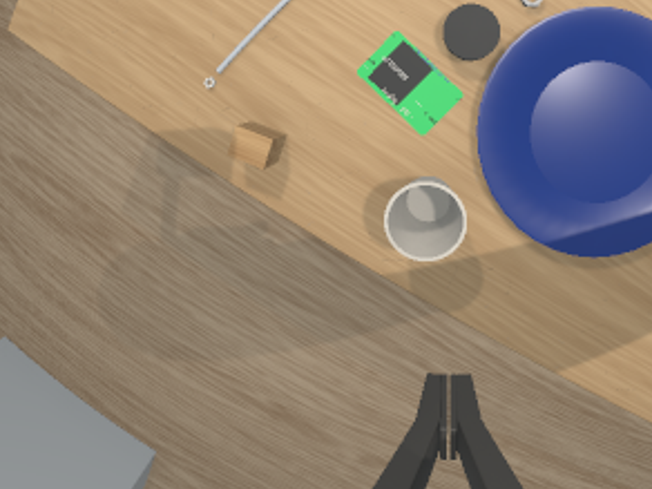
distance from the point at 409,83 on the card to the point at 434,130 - 4.8 centimeters
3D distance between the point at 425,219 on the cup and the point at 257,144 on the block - 16.9 centimeters
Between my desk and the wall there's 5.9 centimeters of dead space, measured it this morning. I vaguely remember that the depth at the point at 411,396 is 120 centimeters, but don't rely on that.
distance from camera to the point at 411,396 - 125 centimeters
